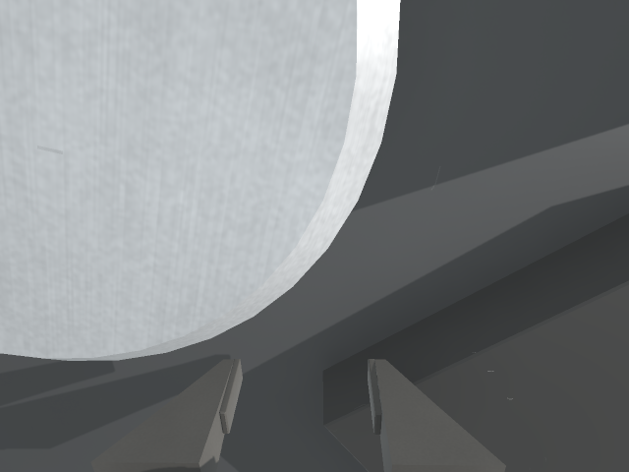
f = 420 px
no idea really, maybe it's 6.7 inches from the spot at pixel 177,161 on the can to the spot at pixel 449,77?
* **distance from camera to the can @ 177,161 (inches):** 1.5
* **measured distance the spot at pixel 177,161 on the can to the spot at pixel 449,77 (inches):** 4.9
